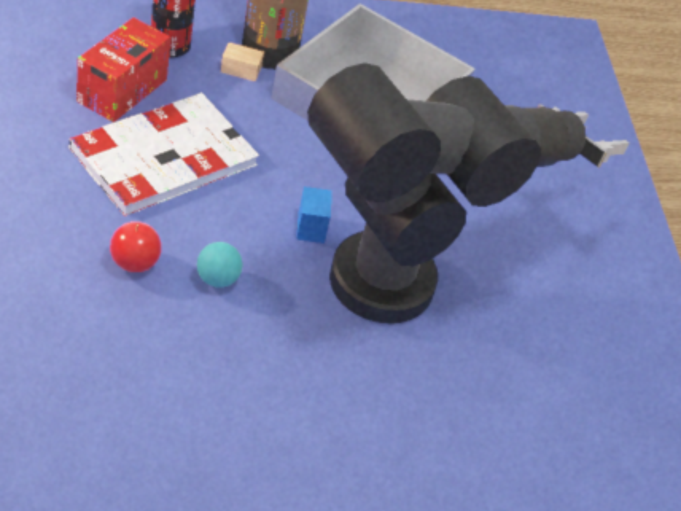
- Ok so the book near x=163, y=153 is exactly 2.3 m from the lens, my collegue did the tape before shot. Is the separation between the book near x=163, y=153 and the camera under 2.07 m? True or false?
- false
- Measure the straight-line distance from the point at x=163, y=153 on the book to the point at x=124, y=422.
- A string stretched from the point at x=163, y=153 on the book to the point at x=124, y=422 would measure 0.58 m.
